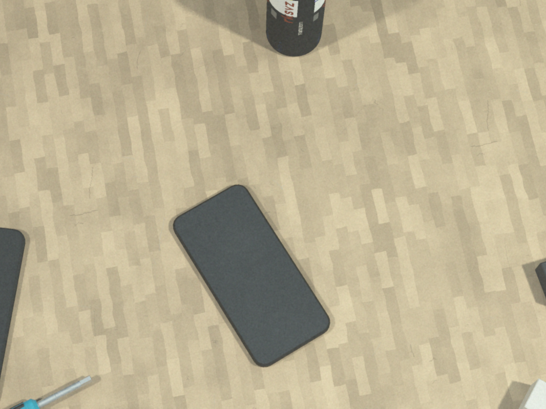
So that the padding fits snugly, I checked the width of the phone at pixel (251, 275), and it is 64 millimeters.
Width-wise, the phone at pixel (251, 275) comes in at 64 millimeters.
